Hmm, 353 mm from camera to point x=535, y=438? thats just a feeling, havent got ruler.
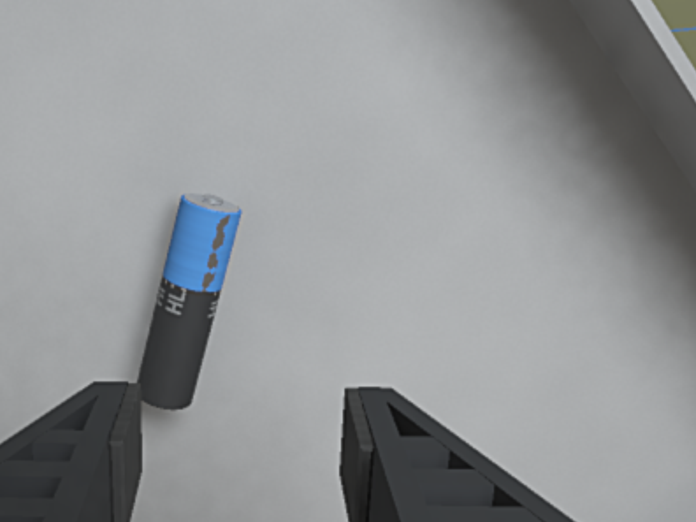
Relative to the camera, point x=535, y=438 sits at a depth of 220 mm.
